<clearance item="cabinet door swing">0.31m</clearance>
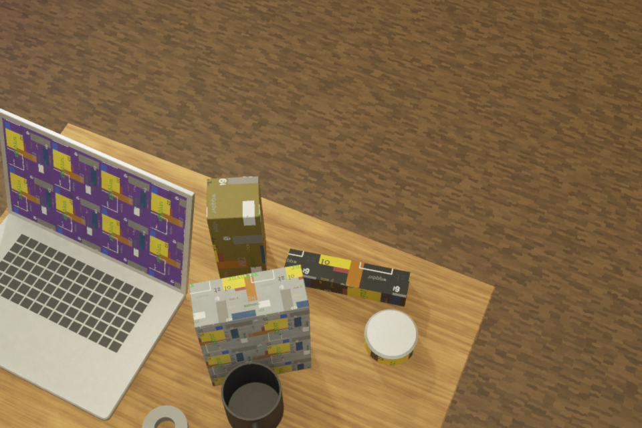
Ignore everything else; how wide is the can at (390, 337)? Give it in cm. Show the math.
Depth ≈ 141.0 cm
Endpoints: (364, 333), (417, 341)
Size in the image = √((417 − 364)² + (341 − 333)²) = 54 px
Focal length ≈ 900 px
True size = depth × size in the image ÷ focal length = 141.0 × 54 ÷ 900 = 8.5 cm
